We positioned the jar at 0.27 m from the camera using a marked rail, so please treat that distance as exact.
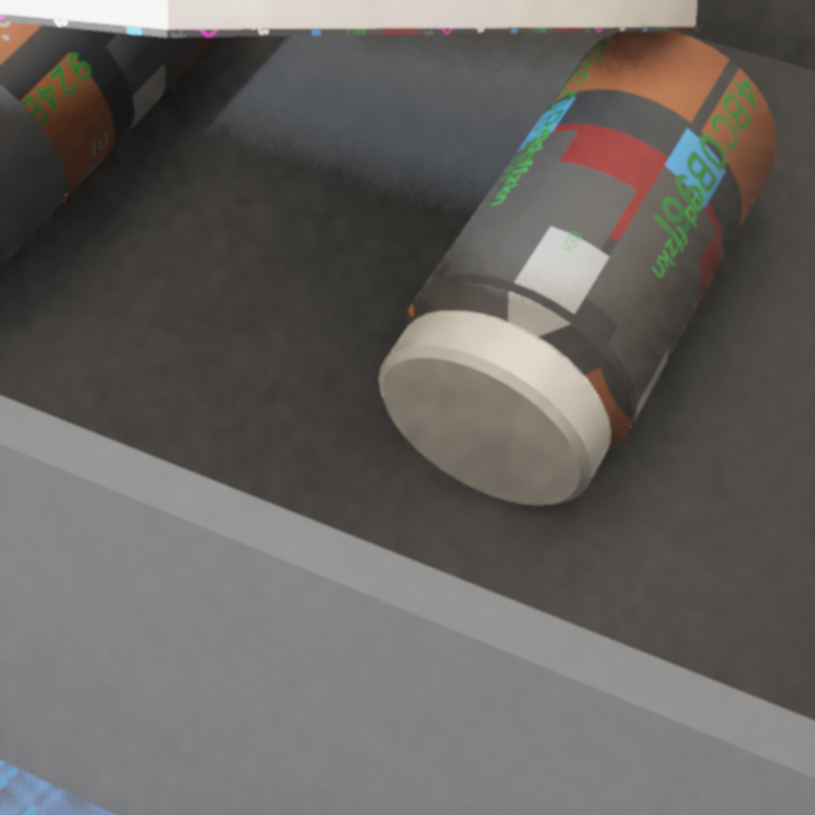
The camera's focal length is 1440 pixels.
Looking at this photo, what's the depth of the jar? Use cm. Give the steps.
Distance ~ 27.0 cm, as given
So the depth is 27.0 cm.
